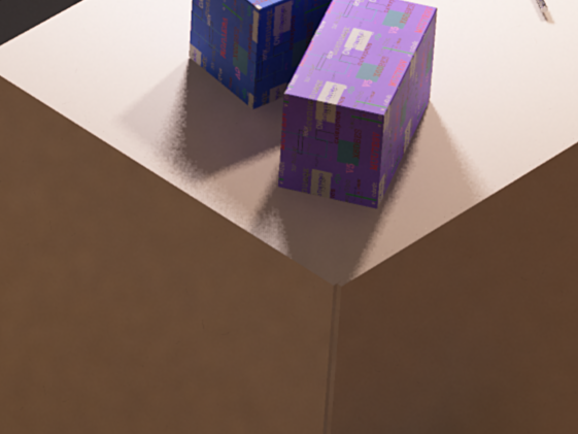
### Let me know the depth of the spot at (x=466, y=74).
3.71 m

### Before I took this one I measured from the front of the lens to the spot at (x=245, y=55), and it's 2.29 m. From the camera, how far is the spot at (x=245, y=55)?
2.29 m

